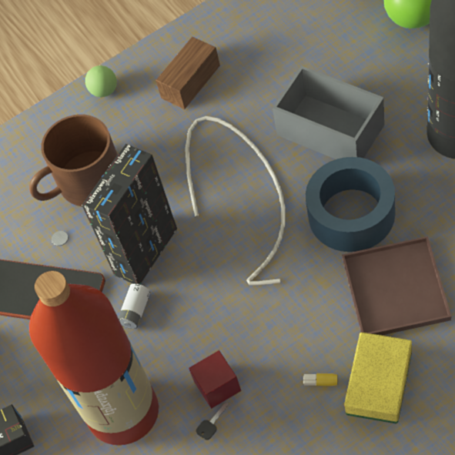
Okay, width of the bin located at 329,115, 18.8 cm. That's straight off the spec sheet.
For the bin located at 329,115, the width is 18.8 cm.
